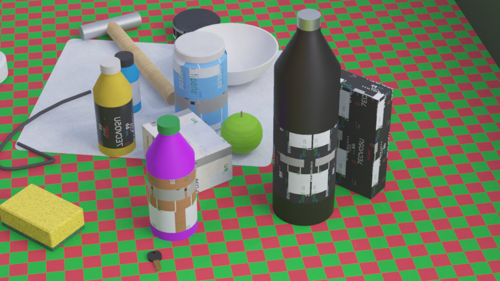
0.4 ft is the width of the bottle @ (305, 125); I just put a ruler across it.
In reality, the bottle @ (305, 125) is 0.4 ft wide.
